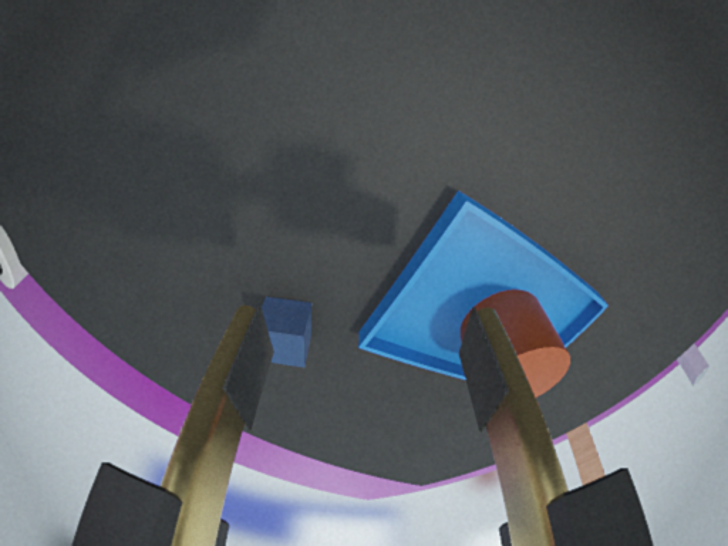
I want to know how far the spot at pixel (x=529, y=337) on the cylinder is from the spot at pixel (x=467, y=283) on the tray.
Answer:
1.8 in
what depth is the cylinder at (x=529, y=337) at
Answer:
5 in
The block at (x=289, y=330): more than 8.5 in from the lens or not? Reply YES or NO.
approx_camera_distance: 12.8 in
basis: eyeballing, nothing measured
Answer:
NO
